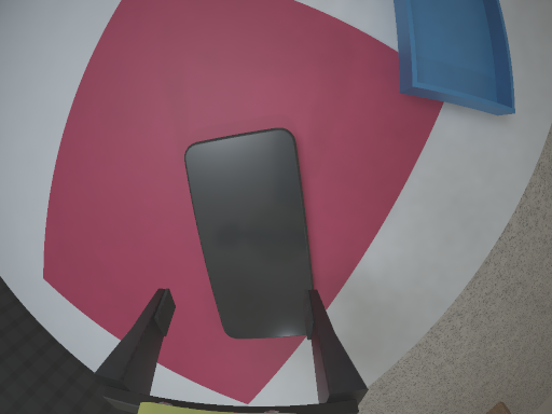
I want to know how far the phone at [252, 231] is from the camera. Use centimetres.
16.3 centimeters
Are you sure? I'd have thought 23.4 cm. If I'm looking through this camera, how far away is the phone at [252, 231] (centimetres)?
16.3 centimeters
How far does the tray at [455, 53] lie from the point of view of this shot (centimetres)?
13.2 centimeters
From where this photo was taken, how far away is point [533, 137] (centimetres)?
14.2 centimeters
